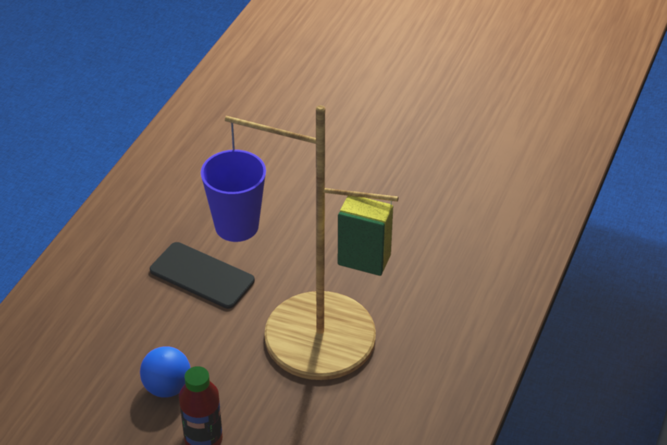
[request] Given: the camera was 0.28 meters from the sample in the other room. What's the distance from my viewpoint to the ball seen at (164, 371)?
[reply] 1.66 meters
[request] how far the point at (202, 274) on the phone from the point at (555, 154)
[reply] 0.61 meters
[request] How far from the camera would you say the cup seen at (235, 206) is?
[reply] 1.54 meters
